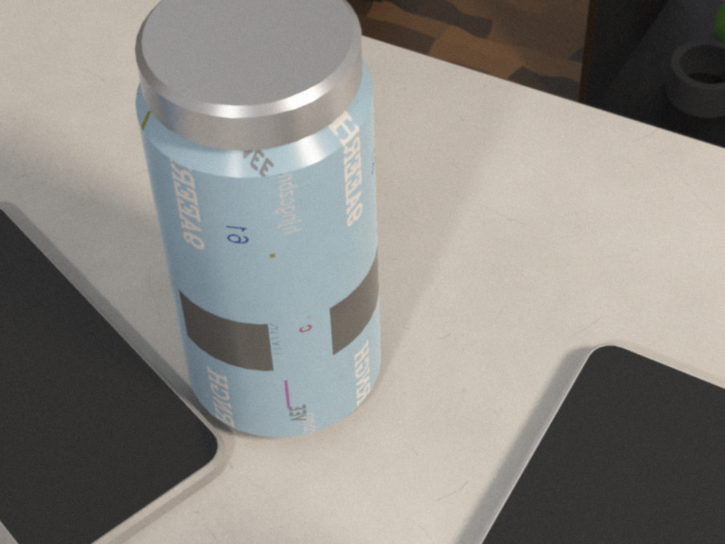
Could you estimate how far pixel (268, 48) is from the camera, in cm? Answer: 36.5
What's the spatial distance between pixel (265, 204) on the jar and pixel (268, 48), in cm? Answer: 3.9
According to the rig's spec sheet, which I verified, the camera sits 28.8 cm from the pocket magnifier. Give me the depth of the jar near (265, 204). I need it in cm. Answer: 37.2
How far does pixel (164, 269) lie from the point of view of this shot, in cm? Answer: 50.5
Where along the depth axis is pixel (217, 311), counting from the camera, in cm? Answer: 40.9
